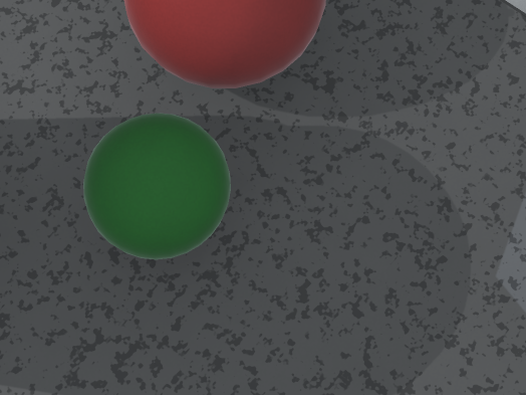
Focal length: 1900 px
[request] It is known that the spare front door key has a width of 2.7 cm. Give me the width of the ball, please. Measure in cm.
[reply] It measures about 4.2 cm.
